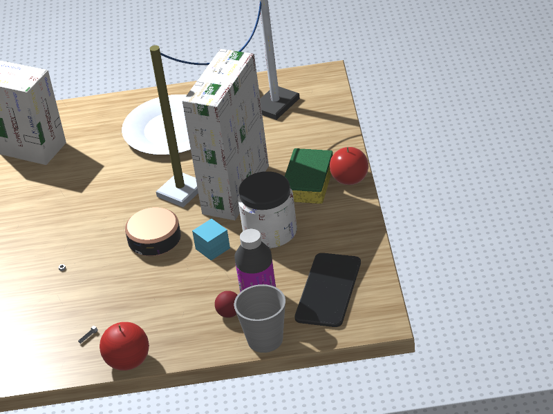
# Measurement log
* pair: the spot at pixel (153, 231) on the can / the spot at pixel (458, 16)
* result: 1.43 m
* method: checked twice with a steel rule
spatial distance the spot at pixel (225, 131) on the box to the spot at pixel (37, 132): 0.28 m
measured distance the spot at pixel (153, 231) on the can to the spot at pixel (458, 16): 1.43 m
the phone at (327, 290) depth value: 1.49 m
